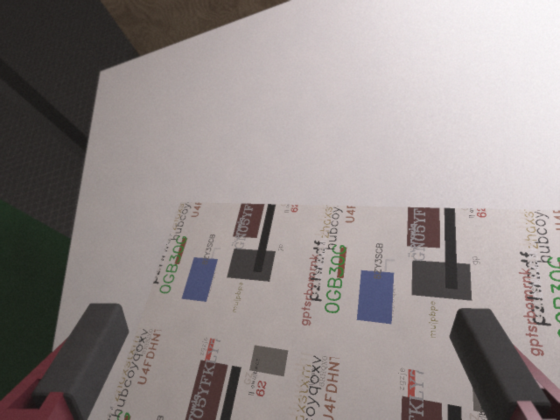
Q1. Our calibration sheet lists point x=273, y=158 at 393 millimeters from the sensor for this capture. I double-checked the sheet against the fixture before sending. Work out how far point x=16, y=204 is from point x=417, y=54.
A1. 2613 millimeters.

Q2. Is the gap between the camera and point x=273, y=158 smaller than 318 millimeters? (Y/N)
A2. N.

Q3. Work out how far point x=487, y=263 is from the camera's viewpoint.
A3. 284 millimeters.

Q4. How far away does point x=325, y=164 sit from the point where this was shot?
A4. 371 millimeters.

